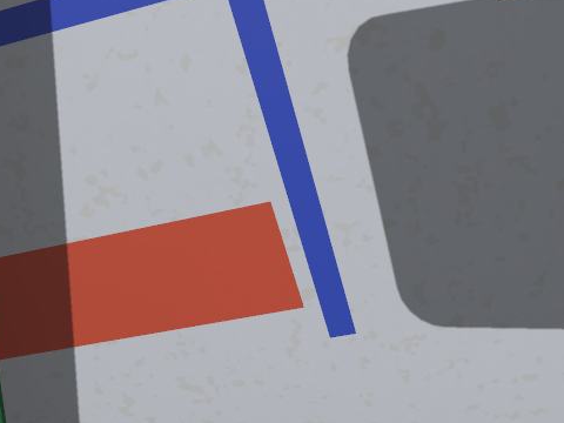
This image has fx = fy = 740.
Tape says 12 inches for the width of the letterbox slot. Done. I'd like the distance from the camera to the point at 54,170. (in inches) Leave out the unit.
3.3
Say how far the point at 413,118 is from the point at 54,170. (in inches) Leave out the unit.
1.6
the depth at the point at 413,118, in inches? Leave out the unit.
3.1
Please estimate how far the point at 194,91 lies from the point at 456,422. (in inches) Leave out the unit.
2.2
